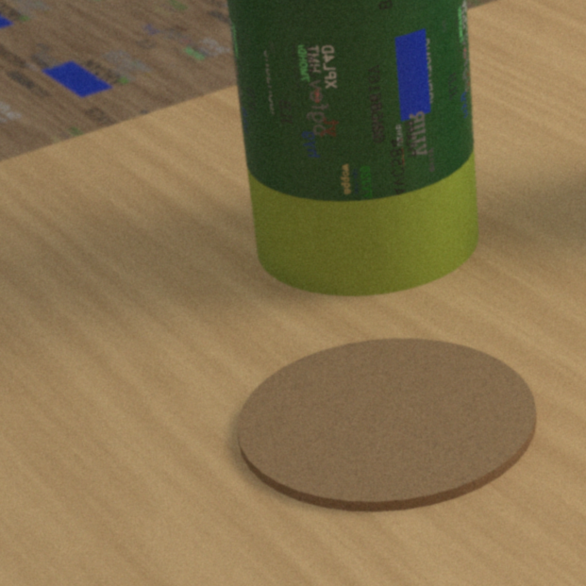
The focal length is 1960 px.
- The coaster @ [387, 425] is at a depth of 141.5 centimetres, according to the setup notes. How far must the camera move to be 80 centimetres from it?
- 61.5 centimetres.
